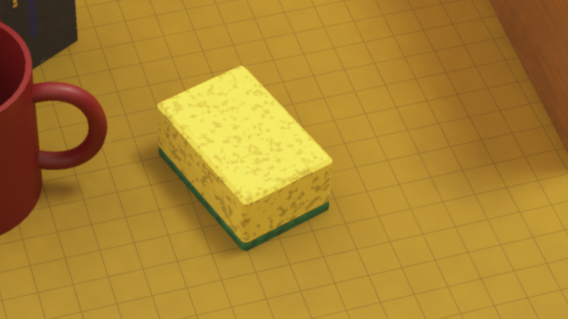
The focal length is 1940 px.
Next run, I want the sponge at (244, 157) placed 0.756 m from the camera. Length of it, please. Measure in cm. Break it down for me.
Depth ≈ 102.7 cm
Opposite edges: (187, 90), (302, 222)
Size in the image = √((302 − 187)² + (222 − 90)²) = 175 px
Actual size = depth × size in the image / focal length = 102.7 × 175 / 1940 = 9.3 cm
